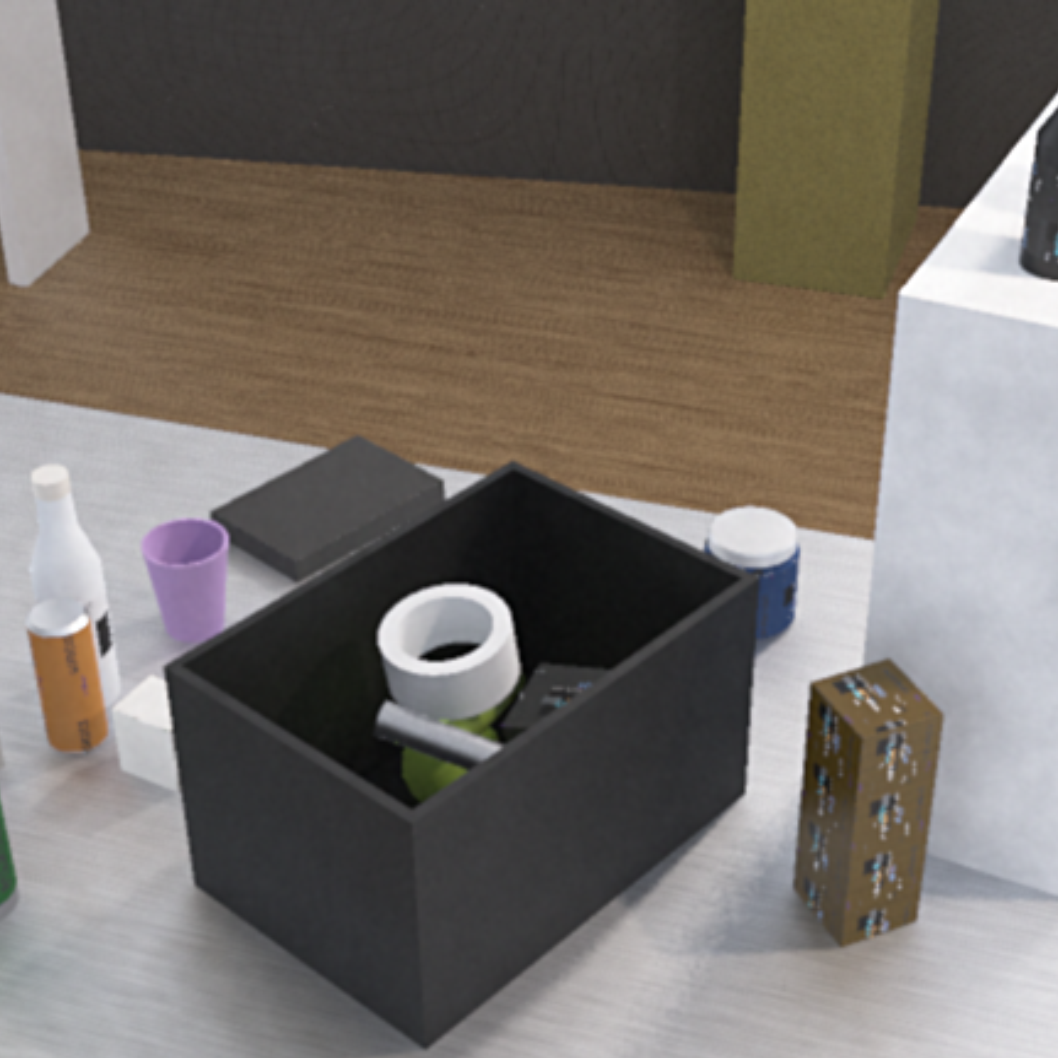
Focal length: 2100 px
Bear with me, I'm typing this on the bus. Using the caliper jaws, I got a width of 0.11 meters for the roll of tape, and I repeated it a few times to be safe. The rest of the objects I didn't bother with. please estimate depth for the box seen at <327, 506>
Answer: 2.33 meters
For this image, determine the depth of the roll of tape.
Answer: 1.85 meters
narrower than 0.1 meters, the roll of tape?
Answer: no
